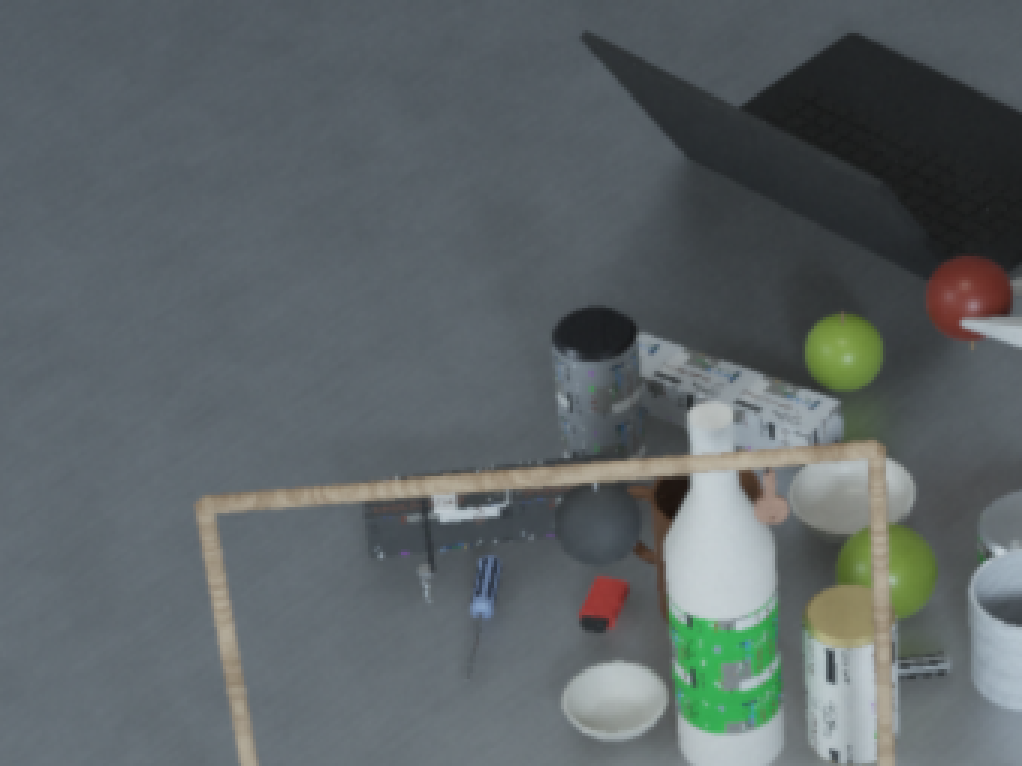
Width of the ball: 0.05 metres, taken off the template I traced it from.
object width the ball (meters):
0.05
